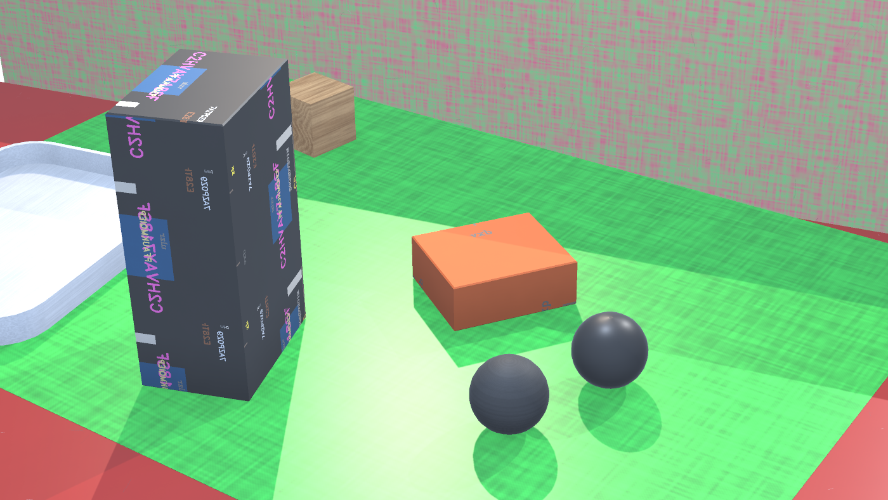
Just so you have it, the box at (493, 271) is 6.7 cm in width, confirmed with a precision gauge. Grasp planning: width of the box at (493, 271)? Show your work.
Real size = 6.7 cm, as given
No estimate is needed, so the answer is 6.7 cm.
